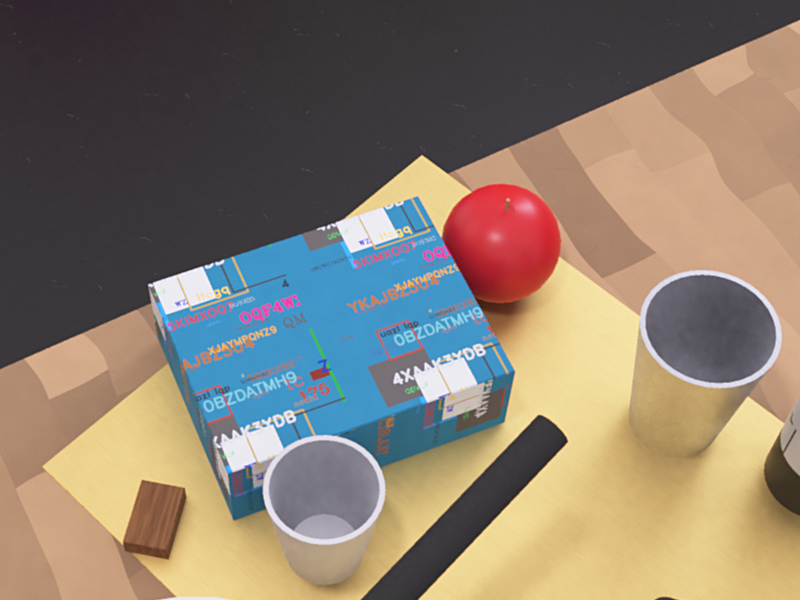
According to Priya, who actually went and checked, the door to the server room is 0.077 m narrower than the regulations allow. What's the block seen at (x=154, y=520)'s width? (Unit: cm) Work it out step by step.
Distance ≈ 90.0 cm
Edges: (131, 512), (177, 526)
Span in the image = √((177 − 131)² + (526 − 512)²) = 48 px
Focal length ≈ 1490 px
Real span = distance × span in the image / focal length = 90.0 × 48 / 1490 = 2.9 cm
